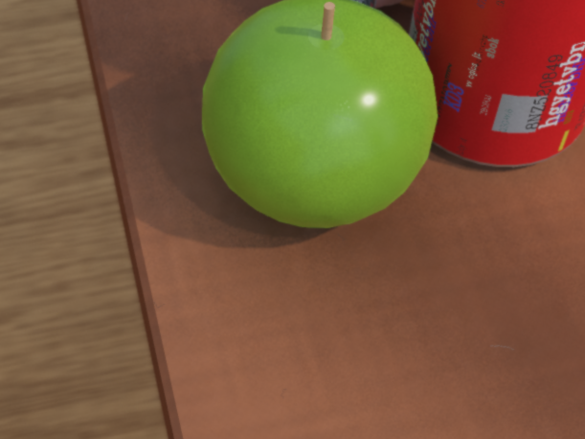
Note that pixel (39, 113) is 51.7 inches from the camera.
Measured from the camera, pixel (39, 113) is 51.7 inches away.
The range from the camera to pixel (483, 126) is 12.3 inches.
